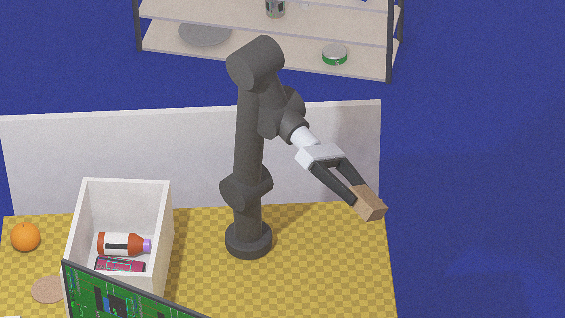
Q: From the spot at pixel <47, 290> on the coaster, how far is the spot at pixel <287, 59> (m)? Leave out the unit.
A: 1.95
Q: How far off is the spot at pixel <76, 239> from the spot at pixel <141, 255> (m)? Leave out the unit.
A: 0.2
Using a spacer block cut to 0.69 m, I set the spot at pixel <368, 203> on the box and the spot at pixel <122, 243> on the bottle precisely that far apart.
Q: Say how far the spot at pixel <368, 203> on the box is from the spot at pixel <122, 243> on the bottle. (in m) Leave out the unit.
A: 0.69
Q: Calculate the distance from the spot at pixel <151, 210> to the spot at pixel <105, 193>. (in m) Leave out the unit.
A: 0.11
